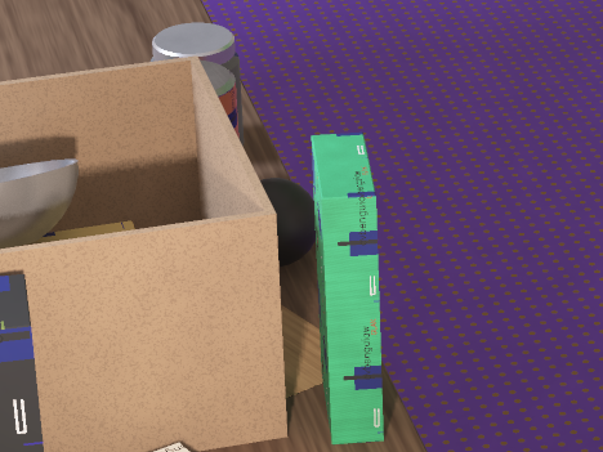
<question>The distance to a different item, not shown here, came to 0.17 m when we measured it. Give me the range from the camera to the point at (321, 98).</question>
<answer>3.97 m</answer>
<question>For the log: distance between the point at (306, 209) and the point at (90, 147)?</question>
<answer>0.17 m</answer>
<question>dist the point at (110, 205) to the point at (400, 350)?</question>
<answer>1.37 m</answer>
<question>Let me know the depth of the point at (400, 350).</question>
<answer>3.31 m</answer>
